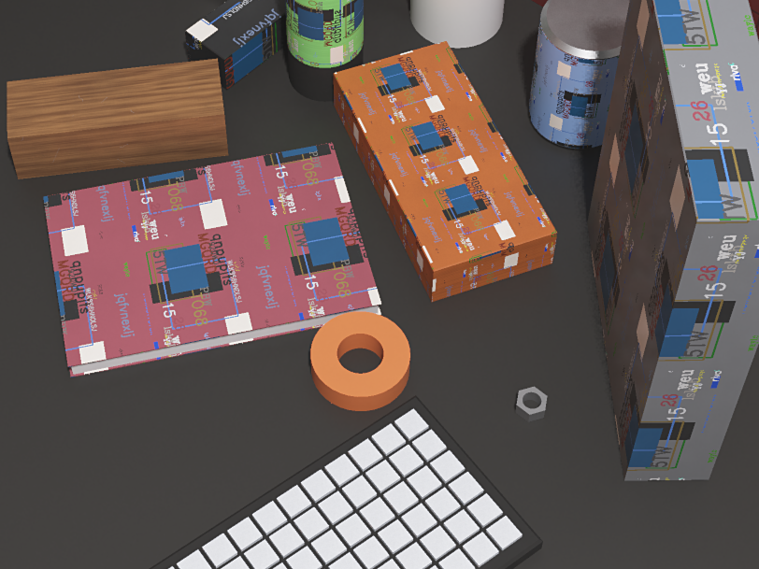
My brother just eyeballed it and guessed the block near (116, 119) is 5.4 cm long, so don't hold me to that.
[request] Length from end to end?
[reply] 16.2 cm
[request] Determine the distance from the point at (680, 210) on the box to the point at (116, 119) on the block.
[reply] 47.6 cm
